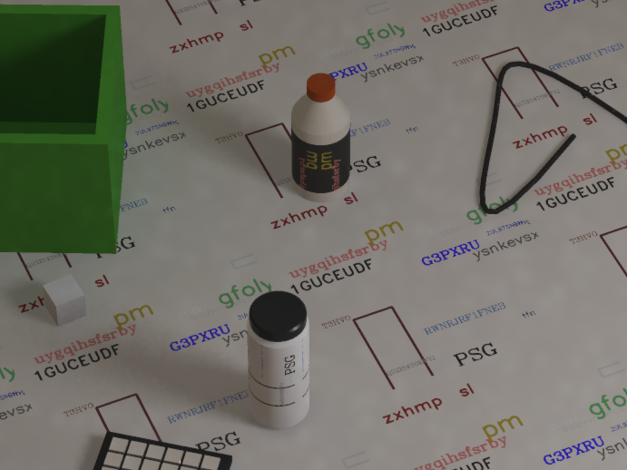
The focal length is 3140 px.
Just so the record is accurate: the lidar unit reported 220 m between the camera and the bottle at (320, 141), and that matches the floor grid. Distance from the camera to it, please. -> 220 m can't be right. It looks like about 3.3 m.
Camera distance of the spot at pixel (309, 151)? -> About 3.31 m.
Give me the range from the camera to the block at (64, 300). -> About 3.24 m.
